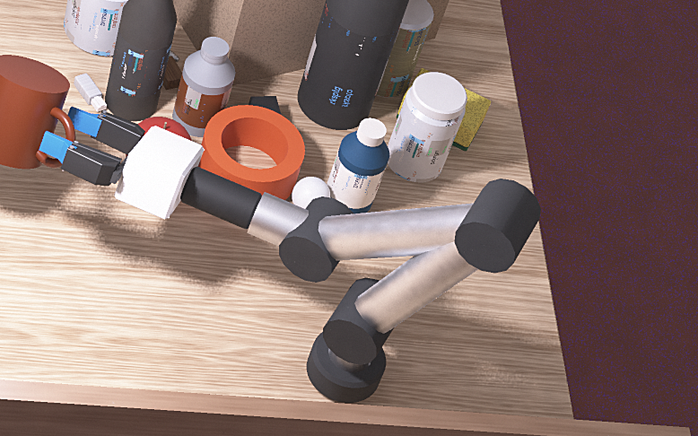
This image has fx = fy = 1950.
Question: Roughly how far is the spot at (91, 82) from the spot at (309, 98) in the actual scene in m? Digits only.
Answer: 0.25

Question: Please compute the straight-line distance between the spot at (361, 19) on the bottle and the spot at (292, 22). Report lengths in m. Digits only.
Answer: 0.13

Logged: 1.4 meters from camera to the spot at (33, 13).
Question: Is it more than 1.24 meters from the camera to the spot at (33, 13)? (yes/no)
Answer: Yes

